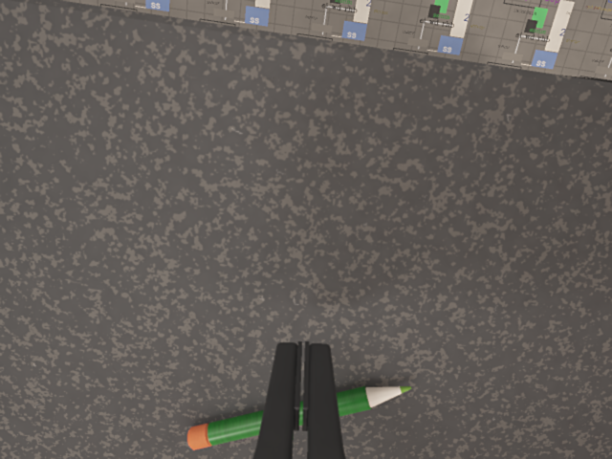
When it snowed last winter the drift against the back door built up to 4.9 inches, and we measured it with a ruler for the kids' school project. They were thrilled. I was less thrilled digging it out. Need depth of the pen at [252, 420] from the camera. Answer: roughly 6.8 inches
